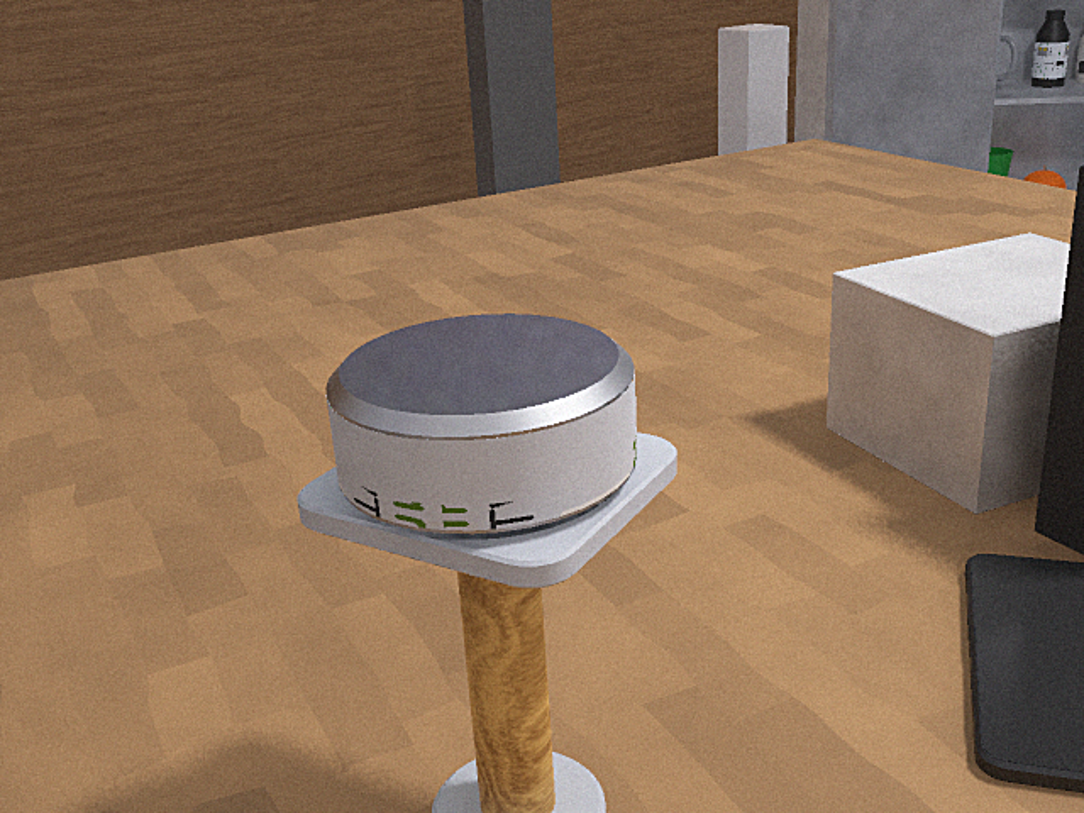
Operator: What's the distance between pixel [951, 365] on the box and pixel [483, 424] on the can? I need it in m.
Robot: 0.338
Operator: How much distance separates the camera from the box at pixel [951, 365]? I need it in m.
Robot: 0.551
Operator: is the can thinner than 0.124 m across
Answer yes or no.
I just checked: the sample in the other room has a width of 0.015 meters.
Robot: Yes
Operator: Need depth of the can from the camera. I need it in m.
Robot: 0.285
